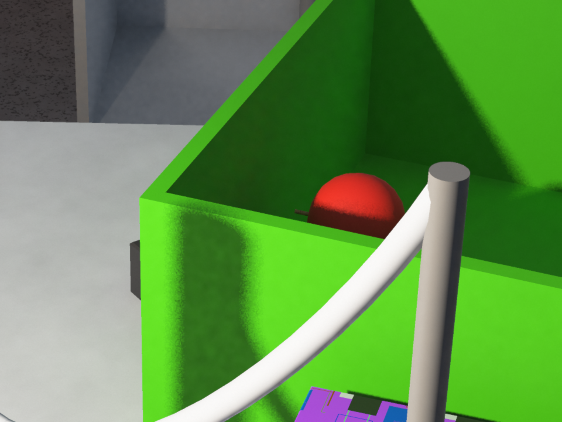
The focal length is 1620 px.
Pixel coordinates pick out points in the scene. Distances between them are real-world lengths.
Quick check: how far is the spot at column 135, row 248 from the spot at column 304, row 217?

13.2 centimeters.

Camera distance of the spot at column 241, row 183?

96.9 centimeters.

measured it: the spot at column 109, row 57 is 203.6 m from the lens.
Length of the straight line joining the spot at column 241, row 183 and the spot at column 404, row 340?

18.4 centimeters.

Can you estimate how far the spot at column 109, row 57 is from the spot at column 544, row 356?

130.7 centimeters.

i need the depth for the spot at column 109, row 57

That 203.6 m doesn't fit this picture. I'd estimate 203.6 centimeters.

